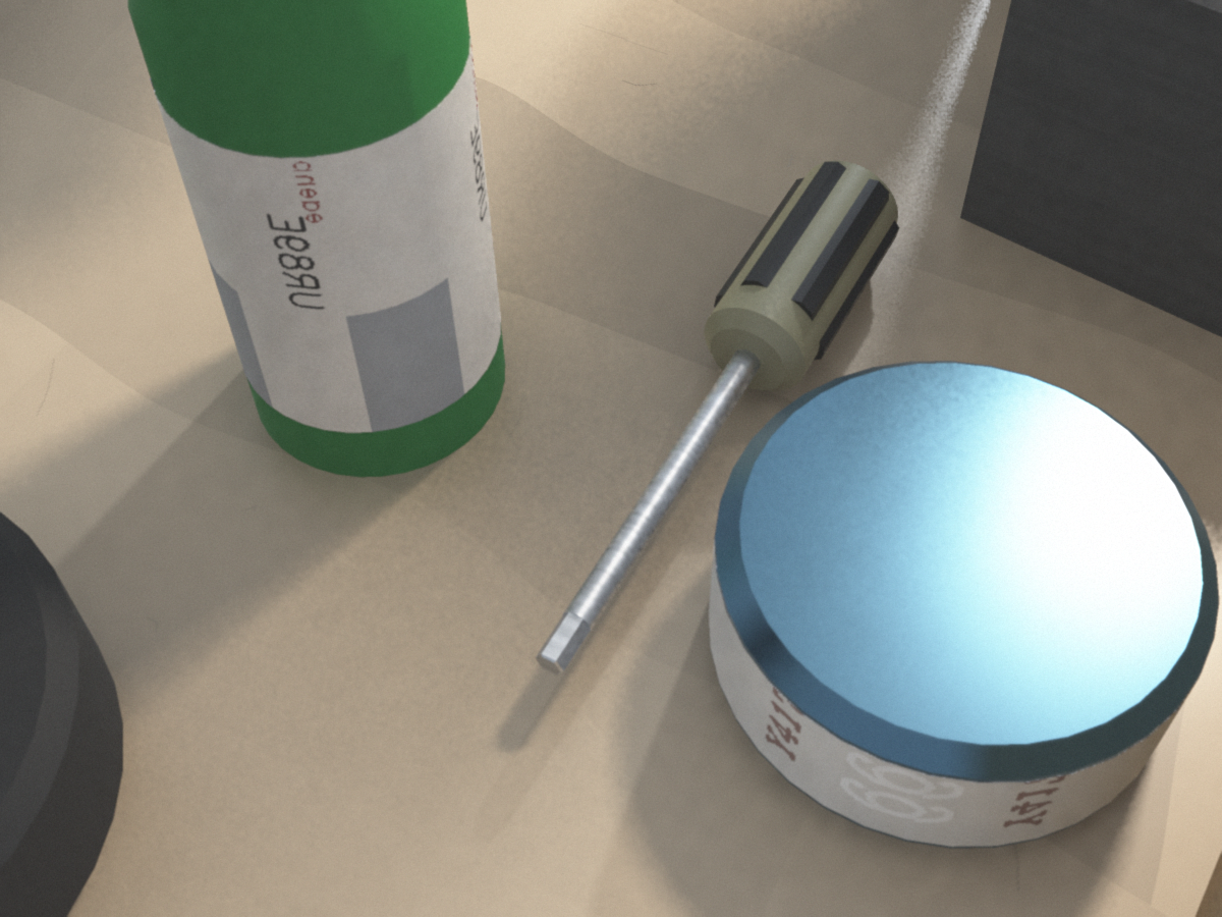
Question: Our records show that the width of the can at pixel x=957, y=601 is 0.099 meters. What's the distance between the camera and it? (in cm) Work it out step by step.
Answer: Physical size: about 9.9 cm (your figure)
Opposite edges: (733, 466), (1164, 732)
Apparent size = sqrt((1164 - 733)^2 + (732 - 466)^2) = 506 px
Focal length: about 1520 px
Depth = focal length * physical size / apparent size = 1520 * 9.9 / 506 = 29.7 cm
